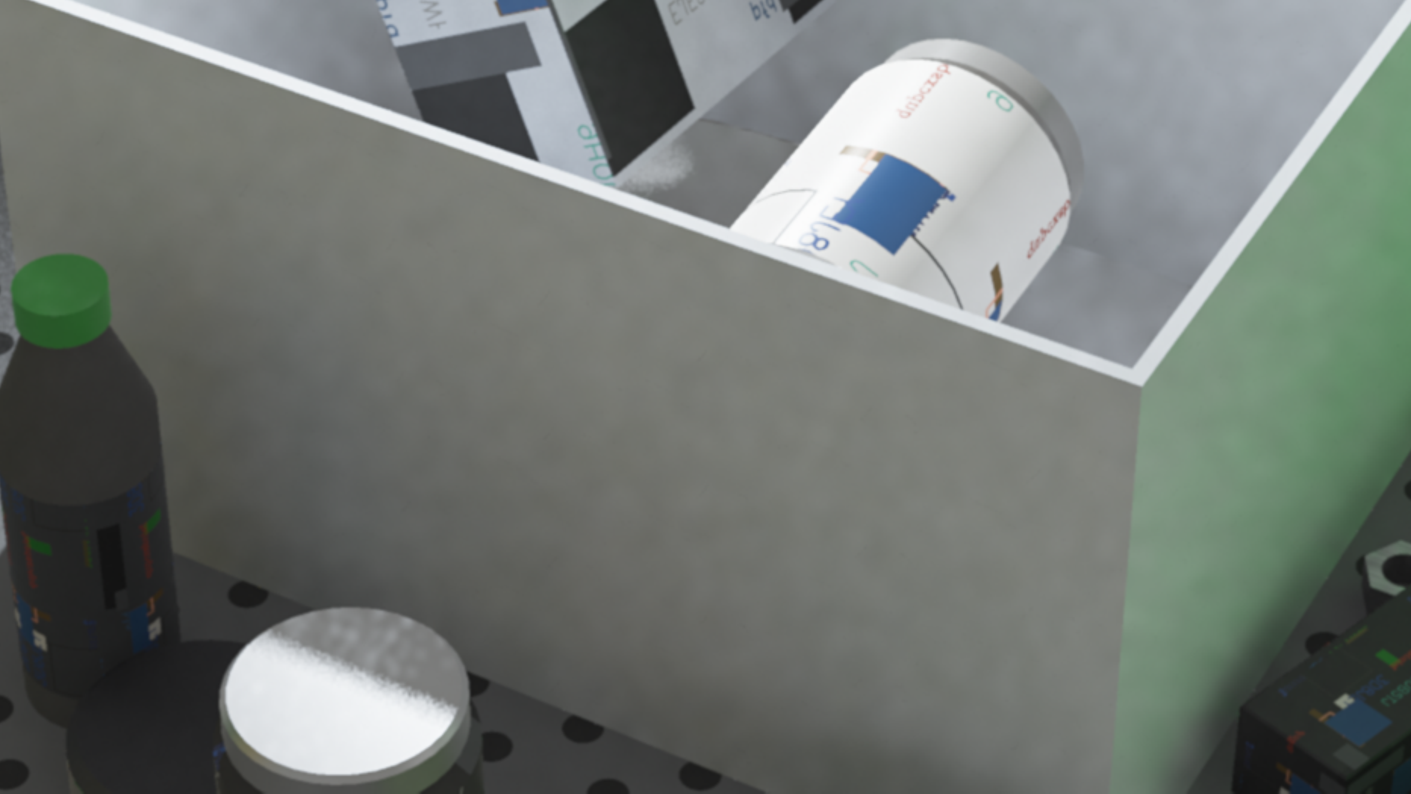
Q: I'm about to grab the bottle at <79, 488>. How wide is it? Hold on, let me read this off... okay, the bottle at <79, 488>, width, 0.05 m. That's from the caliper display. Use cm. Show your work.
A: Actual size: about 5.0 cm, as given
Answer: 5.0 cm
